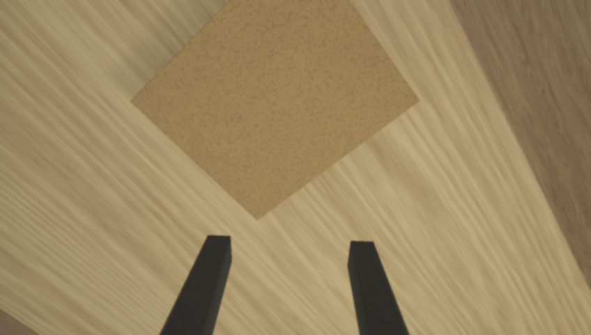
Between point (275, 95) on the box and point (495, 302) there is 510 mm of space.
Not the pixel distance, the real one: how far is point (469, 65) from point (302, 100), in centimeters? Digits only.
20.8

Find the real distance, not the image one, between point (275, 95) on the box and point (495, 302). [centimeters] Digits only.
51

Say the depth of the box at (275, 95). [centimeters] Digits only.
39.6

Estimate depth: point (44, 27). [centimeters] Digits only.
40.6

